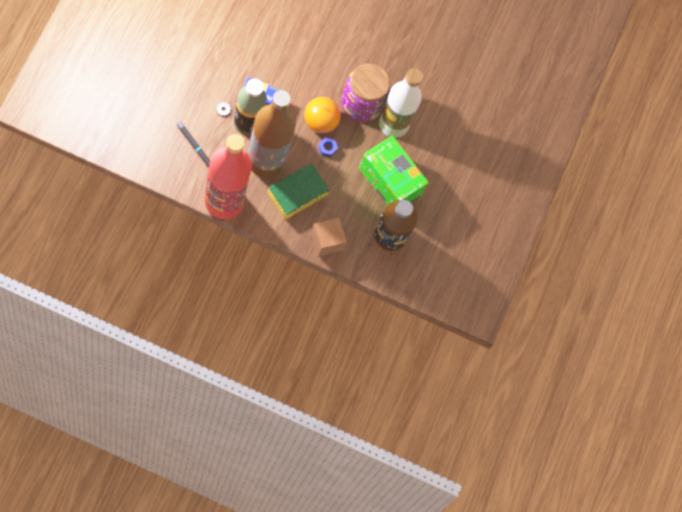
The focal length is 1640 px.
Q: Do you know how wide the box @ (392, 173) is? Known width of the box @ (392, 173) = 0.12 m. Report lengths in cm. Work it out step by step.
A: Physical size ≈ 12.0 cm (as stated)
Answer: 12.0 cm
